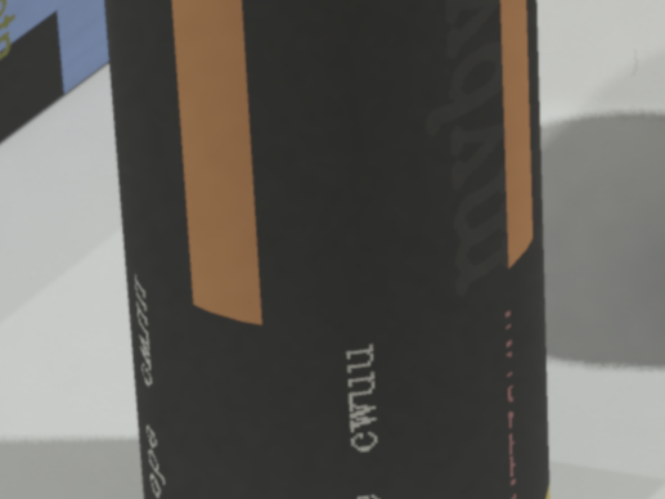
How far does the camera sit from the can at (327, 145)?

Roughly 659 millimetres.

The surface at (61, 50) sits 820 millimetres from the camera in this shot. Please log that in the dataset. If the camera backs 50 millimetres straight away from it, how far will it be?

That would be 870 millimetres.

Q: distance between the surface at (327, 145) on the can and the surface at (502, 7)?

Straight line: 27 millimetres.

